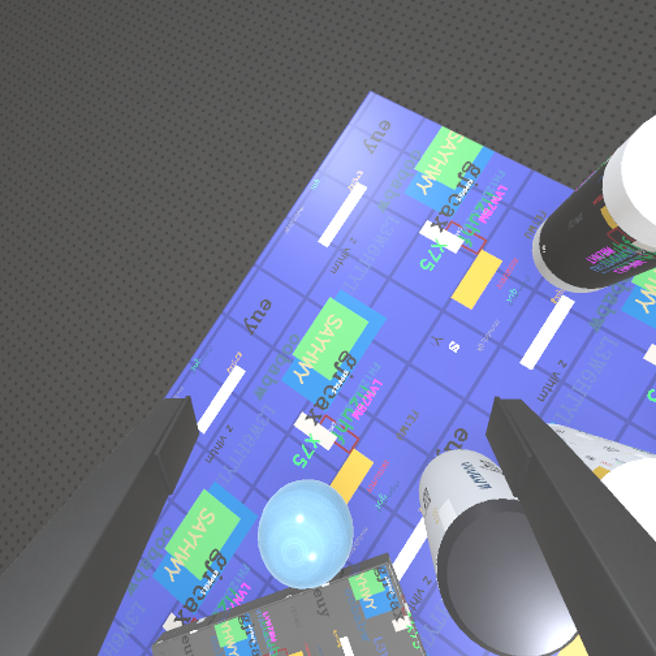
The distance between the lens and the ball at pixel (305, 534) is 9.3 inches.
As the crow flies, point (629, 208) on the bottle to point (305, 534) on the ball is 10 inches.
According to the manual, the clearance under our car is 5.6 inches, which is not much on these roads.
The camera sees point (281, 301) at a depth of 12.8 inches.
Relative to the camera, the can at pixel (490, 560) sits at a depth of 6.6 inches.
